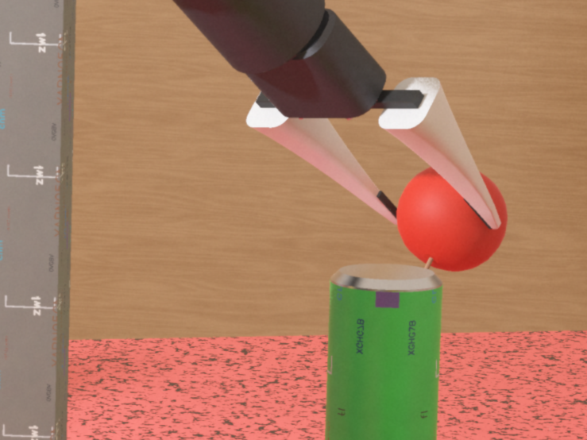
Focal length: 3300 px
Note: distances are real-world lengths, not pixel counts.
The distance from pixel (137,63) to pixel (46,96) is 2.67m.
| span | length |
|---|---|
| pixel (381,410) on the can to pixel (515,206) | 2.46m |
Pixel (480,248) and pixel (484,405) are 0.17m apart.
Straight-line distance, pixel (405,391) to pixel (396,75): 2.46m.
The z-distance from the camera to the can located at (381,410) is 1.54m.
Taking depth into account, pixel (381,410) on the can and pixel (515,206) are 2.46m apart.
